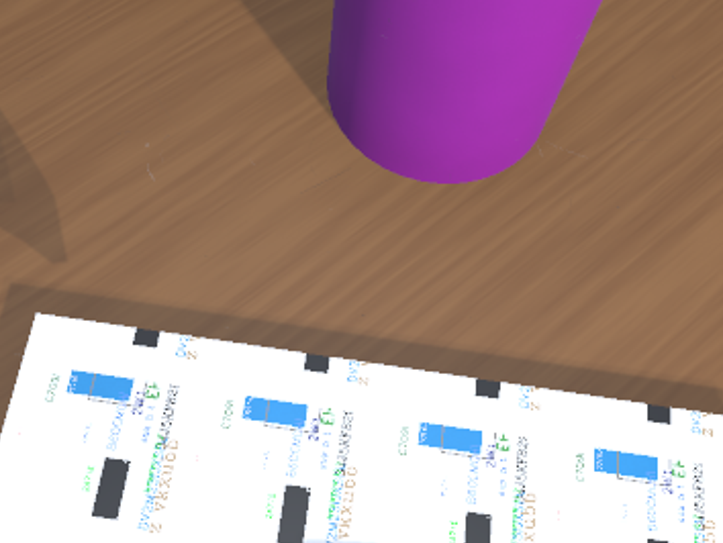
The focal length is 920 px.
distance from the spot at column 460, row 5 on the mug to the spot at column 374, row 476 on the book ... 13.9 cm
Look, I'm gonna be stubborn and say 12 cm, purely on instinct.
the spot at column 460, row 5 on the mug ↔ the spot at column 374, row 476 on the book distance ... 13.9 cm
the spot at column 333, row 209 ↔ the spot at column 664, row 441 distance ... 13.7 cm
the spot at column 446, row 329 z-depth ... 31.7 cm
